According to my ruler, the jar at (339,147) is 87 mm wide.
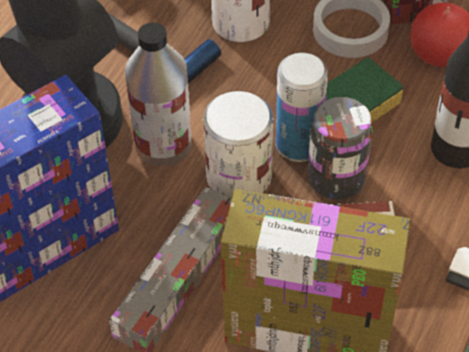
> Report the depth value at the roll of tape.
1939 mm
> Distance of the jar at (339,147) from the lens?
1599 mm
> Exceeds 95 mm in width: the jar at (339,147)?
No
